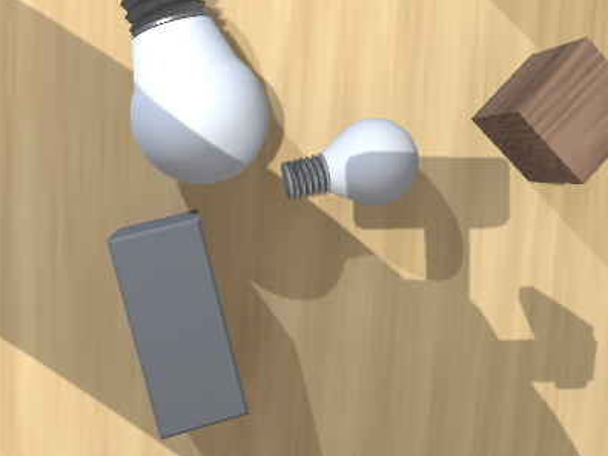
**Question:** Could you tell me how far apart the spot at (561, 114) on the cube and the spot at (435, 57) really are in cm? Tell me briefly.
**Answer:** About 5.2 centimetres apart.

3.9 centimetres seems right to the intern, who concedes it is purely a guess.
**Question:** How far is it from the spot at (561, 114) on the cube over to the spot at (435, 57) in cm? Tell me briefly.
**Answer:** roughly 5.2 centimetres

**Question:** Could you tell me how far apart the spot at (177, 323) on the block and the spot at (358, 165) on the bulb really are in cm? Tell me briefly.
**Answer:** The distance is about 7.7 centimetres.

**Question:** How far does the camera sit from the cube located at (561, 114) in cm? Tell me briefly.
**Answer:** Close to 21.2 centimetres.

